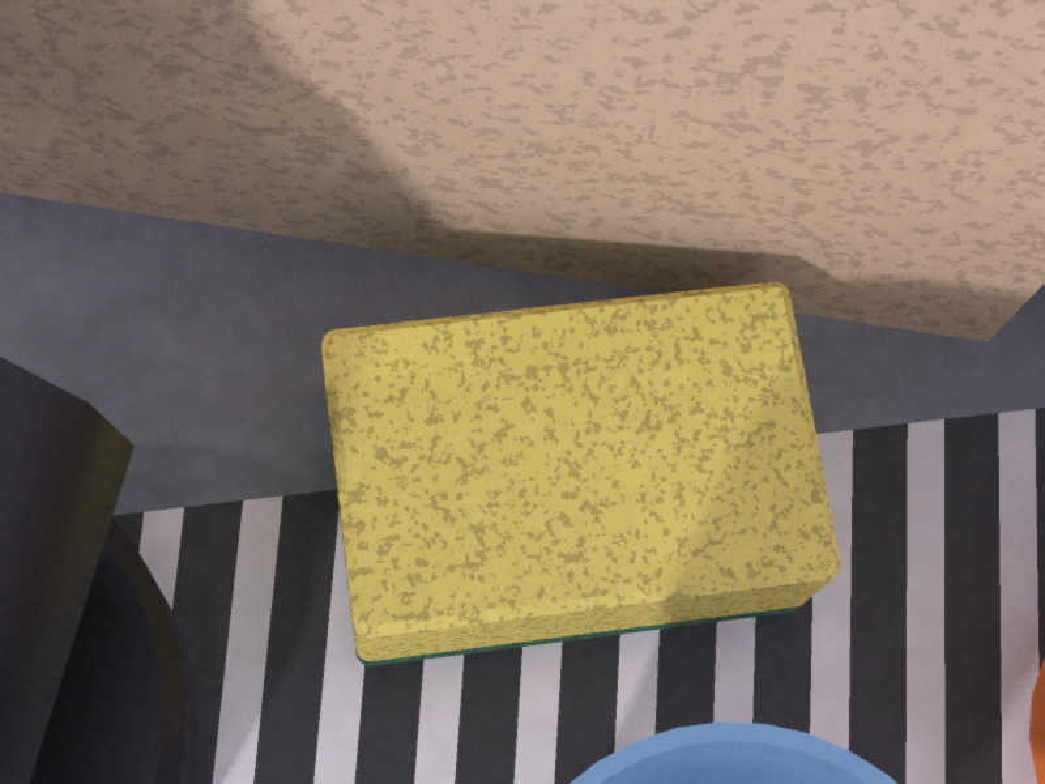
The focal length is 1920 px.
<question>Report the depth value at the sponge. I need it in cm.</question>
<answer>37.9 centimetres</answer>
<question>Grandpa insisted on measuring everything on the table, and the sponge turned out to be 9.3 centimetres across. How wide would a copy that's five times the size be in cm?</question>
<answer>46.5 centimetres</answer>
